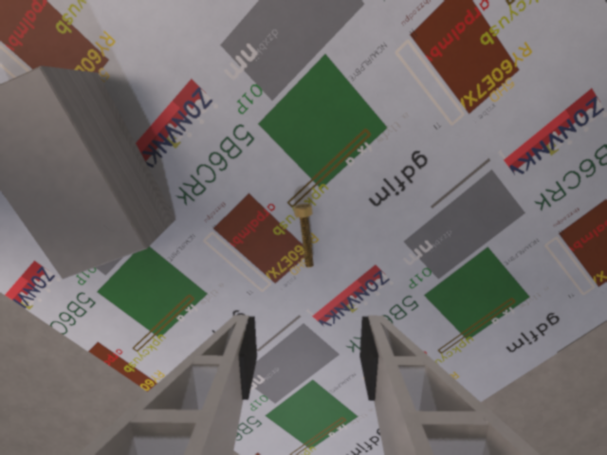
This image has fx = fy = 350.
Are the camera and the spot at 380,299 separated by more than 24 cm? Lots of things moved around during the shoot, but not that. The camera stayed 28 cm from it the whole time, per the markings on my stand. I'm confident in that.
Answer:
Yes.
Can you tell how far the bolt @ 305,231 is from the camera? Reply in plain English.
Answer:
The range from the camera to the bolt @ 305,231 is 25 cm.
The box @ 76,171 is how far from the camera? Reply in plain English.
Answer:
Relative to the camera, the box @ 76,171 sits at a depth of 19 cm.
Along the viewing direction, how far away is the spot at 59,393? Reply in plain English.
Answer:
Relative to the camera, the spot at 59,393 sits at a depth of 157 cm.
